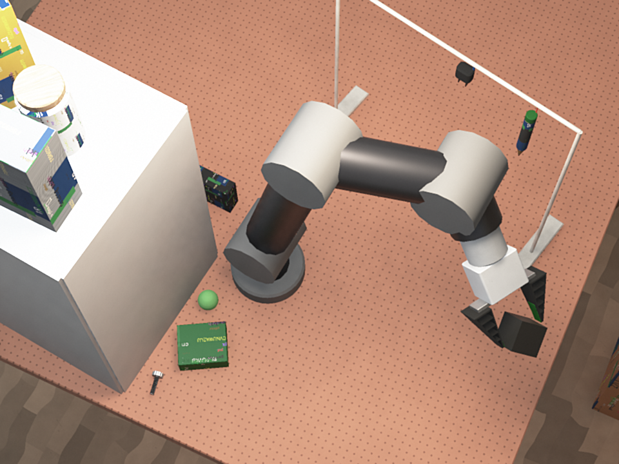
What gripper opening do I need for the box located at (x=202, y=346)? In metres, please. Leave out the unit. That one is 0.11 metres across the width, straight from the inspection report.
0.11
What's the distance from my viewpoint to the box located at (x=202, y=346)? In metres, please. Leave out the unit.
2.49
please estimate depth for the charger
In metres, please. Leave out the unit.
2.19
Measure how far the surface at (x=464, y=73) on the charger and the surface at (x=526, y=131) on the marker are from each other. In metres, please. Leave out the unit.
0.17
